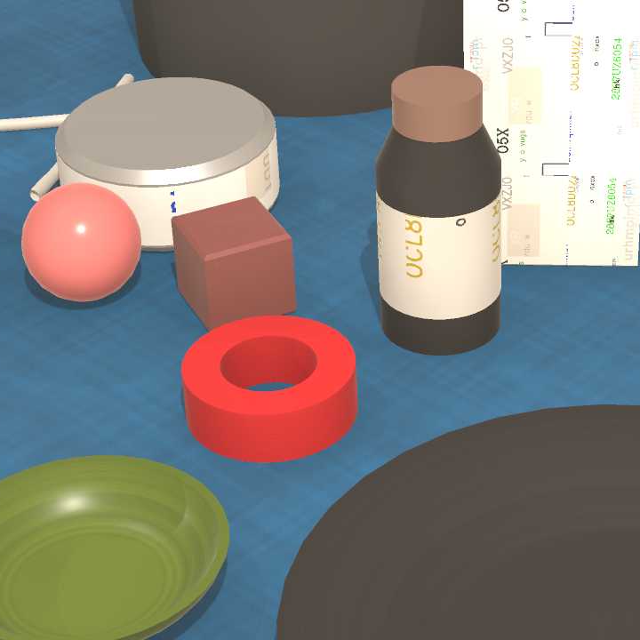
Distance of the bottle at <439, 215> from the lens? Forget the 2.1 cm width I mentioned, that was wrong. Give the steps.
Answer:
Actual span ≈ 4.1 cm
Edge pixels: (377, 210), (500, 210)
Span in the image = 500 − 377 = 123 px
Focal length ≈ 1920 px
Distance = focal length × actual span ÷ span in the image = 1920 × 4.1 ÷ 123 = 64.0 cm
